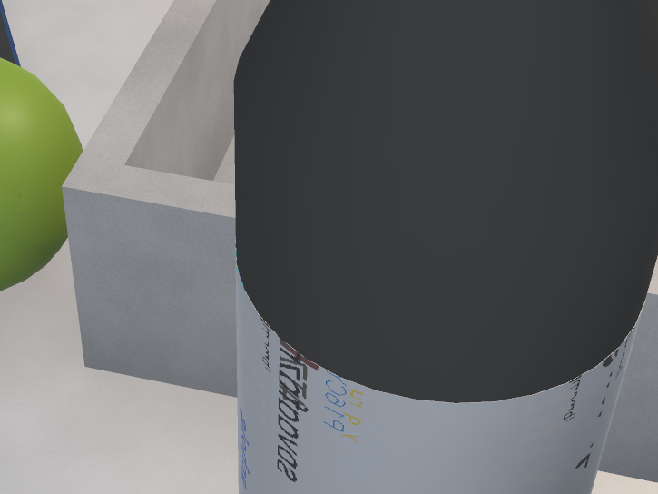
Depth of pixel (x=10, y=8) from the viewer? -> Approximately 22.4 inches.
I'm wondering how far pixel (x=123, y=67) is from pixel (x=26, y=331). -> I get 6 inches.
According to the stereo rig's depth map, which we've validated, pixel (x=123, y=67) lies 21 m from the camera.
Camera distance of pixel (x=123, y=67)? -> That 21 m doesn't fit this picture. I'd estimate 21.3 inches.
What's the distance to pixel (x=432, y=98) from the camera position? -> Around 7.2 inches.
